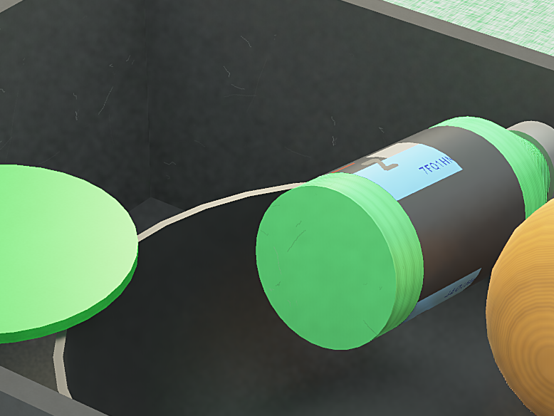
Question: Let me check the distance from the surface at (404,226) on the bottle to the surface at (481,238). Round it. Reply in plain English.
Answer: That's roughly 4 centimetres.

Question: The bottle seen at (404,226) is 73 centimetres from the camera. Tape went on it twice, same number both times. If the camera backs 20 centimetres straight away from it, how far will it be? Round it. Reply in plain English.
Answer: It works out to 93 centimetres.

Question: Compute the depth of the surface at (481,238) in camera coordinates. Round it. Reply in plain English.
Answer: Depth: 76 centimetres.

